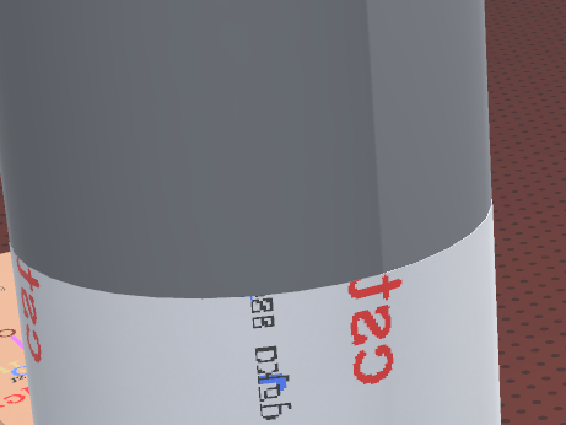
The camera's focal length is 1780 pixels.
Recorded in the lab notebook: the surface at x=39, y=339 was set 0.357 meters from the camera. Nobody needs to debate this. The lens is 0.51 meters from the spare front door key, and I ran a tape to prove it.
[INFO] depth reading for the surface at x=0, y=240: 3.767 meters
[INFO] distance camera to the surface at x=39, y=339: 0.357 meters
